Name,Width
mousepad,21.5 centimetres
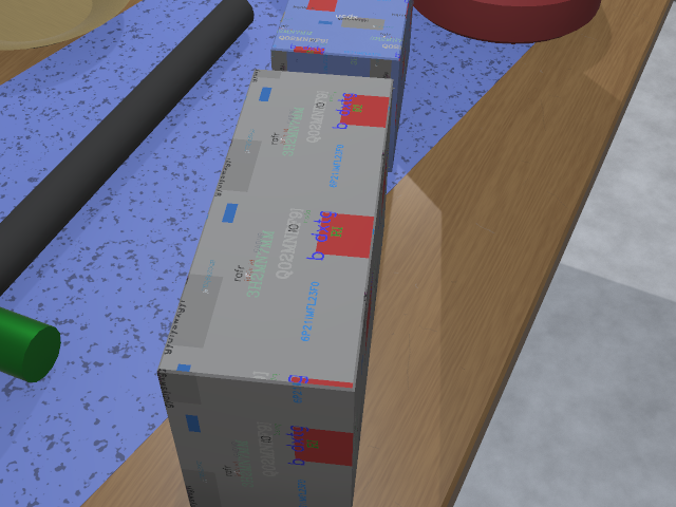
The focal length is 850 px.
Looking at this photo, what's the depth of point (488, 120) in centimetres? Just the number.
52.6
